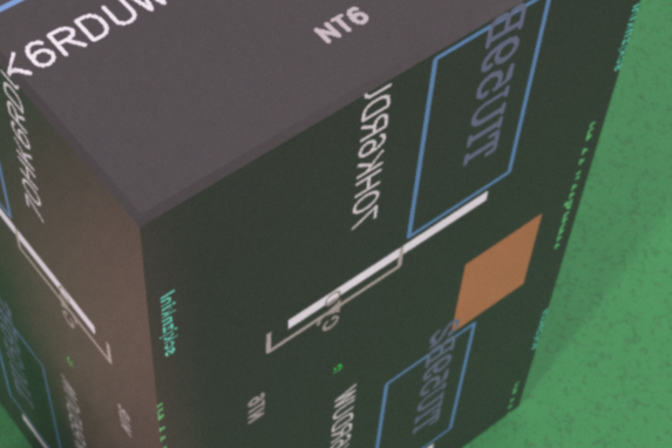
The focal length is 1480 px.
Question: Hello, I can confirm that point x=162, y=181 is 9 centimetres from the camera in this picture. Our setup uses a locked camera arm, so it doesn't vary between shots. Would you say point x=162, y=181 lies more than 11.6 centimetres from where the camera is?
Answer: no

